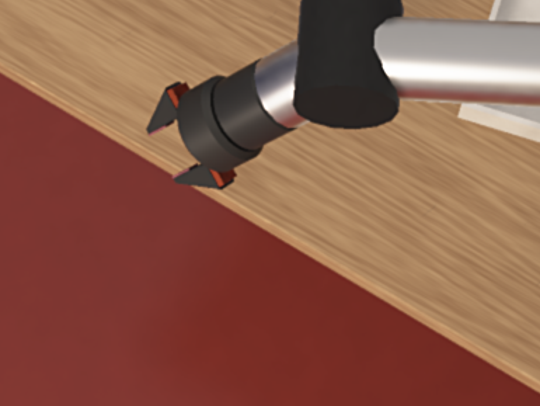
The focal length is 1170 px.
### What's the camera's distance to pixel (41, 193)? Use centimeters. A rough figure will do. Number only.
207

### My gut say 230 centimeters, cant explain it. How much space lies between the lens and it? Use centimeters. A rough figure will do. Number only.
207

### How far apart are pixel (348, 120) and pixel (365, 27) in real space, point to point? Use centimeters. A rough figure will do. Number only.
8

